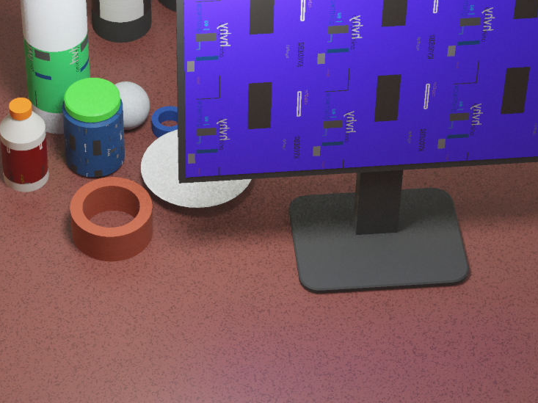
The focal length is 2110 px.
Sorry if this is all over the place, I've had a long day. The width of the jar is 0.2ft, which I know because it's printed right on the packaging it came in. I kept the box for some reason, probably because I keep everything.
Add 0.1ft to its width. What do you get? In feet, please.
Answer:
0.3ft
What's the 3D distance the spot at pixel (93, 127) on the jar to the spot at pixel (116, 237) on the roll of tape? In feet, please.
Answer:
roughly 0.4ft
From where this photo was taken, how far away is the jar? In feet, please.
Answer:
roughly 7.1ft
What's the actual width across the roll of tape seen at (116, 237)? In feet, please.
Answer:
roughly 0.3ft
